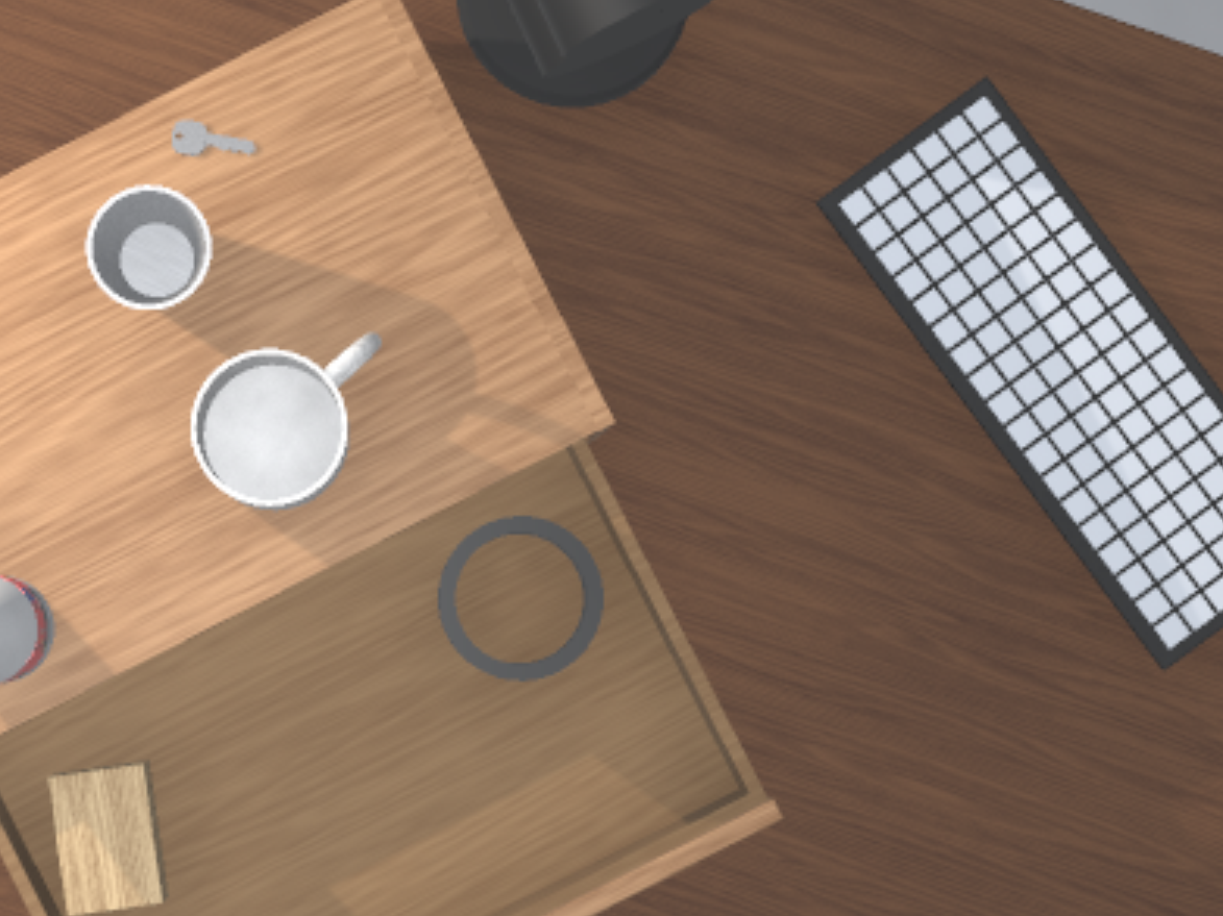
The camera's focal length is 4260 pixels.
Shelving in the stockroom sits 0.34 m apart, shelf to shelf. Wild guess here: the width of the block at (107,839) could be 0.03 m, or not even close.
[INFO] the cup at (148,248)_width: 0.07 m
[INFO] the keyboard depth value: 2.61 m
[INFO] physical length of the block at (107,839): 0.08 m
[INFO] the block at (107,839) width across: 0.06 m
